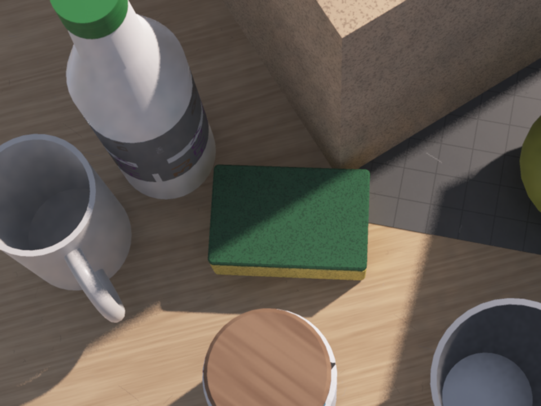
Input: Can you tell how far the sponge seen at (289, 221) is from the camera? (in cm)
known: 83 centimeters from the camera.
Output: It's 83 centimetres, as stated.
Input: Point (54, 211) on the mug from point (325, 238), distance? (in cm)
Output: Straight line: 22.6 centimetres.
